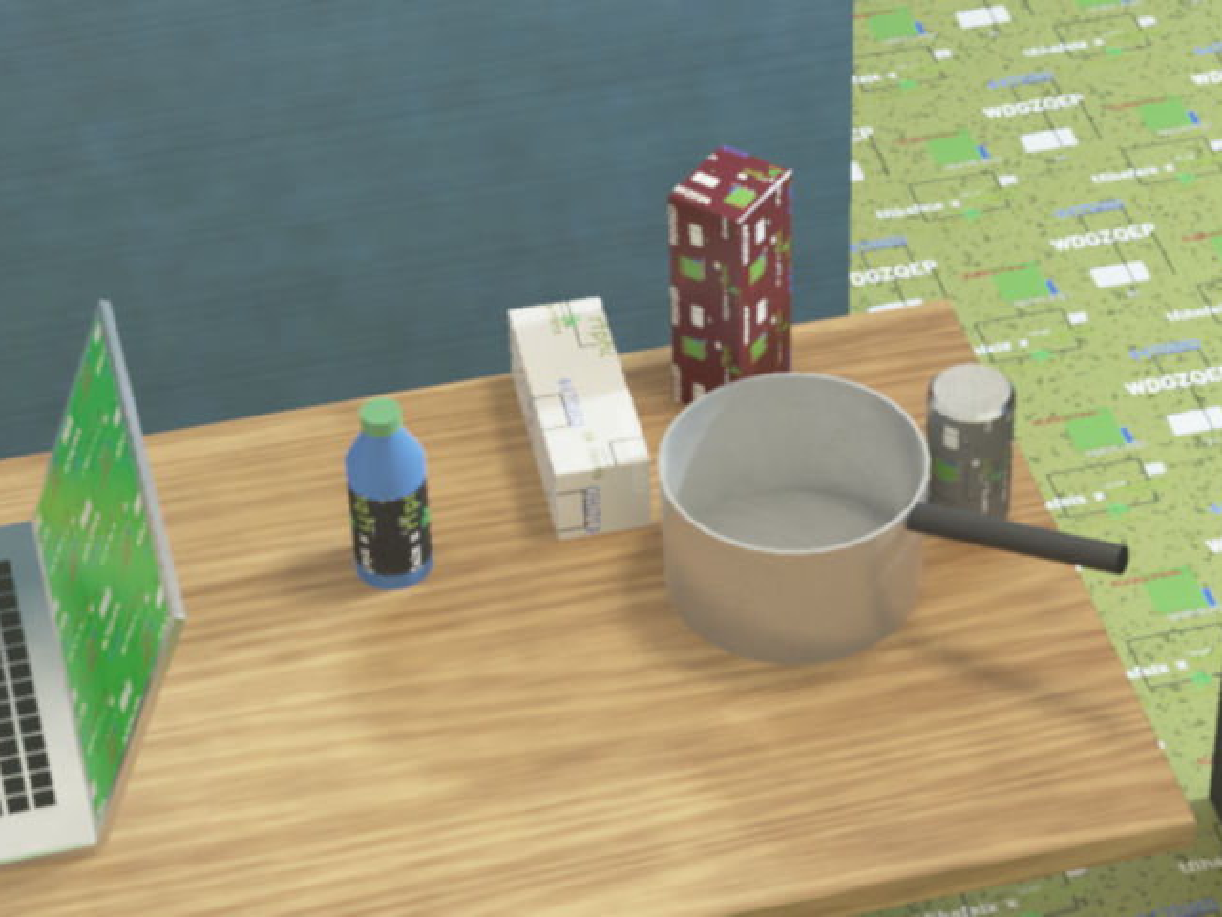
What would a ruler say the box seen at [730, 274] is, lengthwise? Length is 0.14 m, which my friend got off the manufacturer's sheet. 0.14 m.
